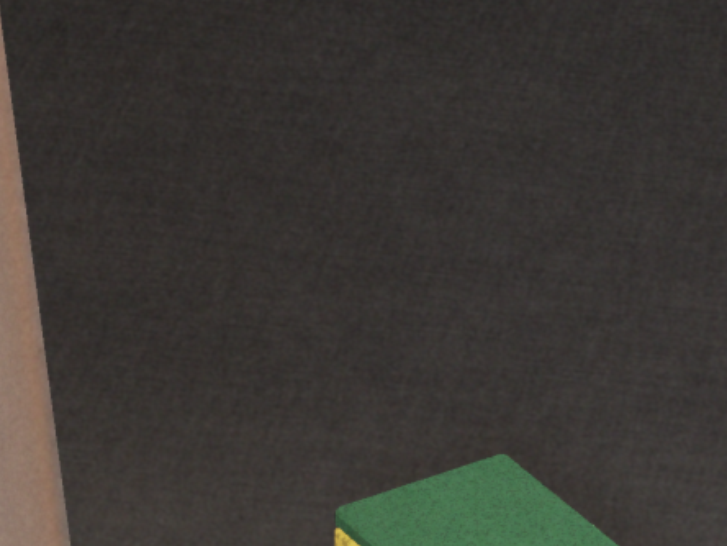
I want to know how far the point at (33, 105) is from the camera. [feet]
5.7
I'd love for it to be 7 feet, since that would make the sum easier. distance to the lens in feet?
5.7
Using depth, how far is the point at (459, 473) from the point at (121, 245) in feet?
0.7
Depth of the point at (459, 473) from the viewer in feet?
4.9
